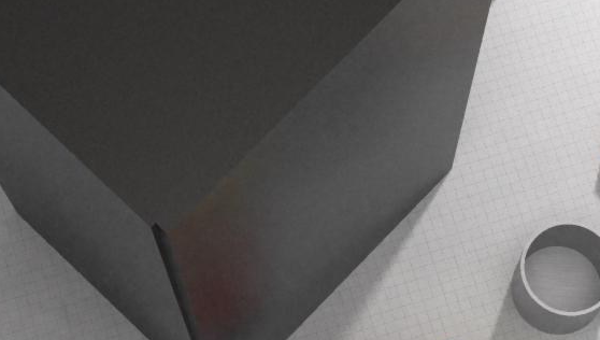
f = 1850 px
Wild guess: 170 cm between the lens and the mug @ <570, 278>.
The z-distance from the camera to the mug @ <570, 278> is 154.2 cm.
